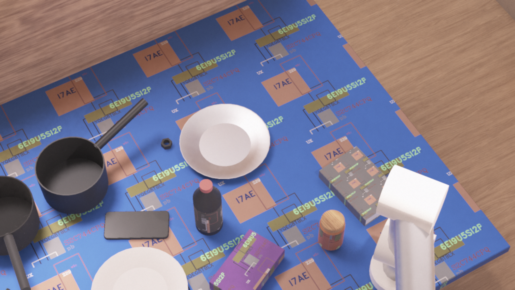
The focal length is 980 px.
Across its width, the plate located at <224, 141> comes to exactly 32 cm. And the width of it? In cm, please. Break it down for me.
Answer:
True span = 32.0 cm (as stated)
There's nothing to calculate: the width is 32.0 cm.
